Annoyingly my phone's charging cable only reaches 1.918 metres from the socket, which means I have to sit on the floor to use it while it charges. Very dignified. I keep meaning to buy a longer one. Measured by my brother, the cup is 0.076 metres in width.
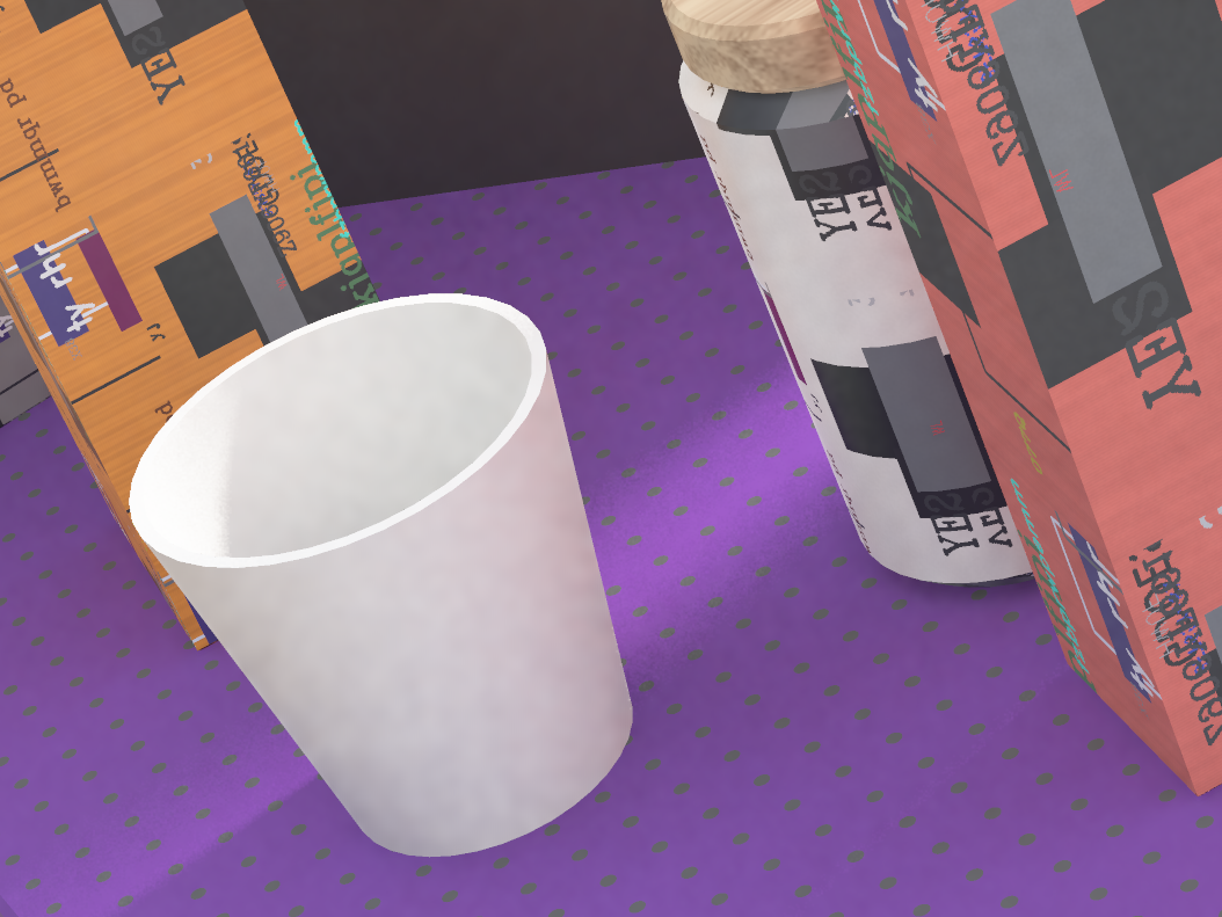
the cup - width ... 0.076 metres.
